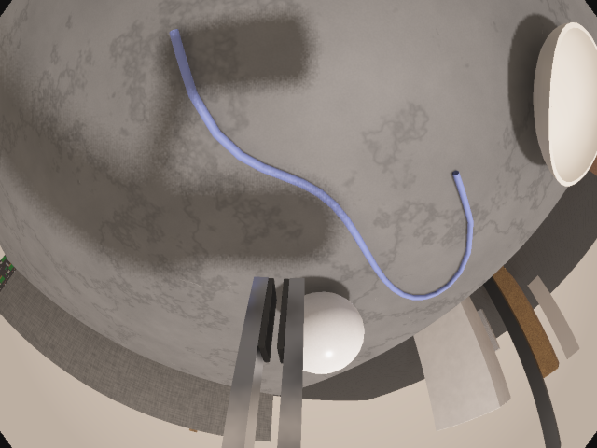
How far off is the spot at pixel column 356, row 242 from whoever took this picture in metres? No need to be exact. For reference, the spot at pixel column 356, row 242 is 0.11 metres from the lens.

0.11

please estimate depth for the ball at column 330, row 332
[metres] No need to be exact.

0.1

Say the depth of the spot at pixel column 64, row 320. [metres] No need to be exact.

0.24

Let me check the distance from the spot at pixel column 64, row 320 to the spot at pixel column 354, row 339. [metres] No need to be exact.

0.52

